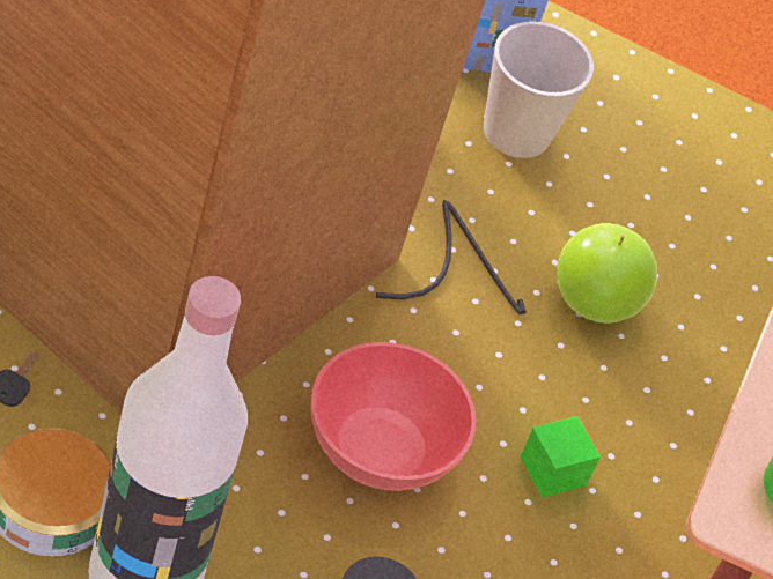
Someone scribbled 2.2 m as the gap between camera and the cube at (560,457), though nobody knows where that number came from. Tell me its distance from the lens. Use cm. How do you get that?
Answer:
Actual size ≈ 5.0 cm
Opposite edges: (529, 473), (591, 439)
Apparent size = √((591 − 529)² + (473 − 439)²) = 71 px
Focal length ≈ 2450 px
Distance from the camera = focal length × actual size ÷ apparent size = 2450 × 5.0 ÷ 71 = 172.5 cm
